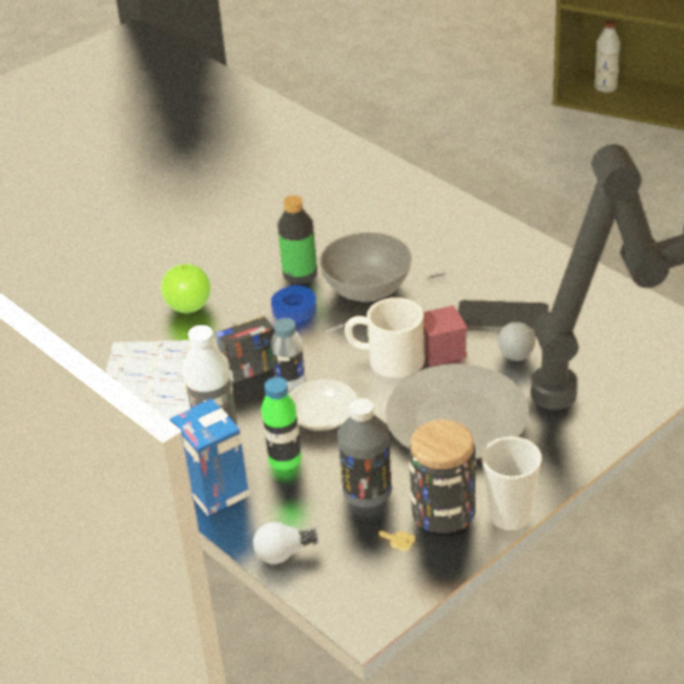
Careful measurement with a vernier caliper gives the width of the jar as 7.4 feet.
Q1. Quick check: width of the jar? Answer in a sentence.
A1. That 7.4 feet doesn't fit this picture. I'd estimate 0.3 feet.

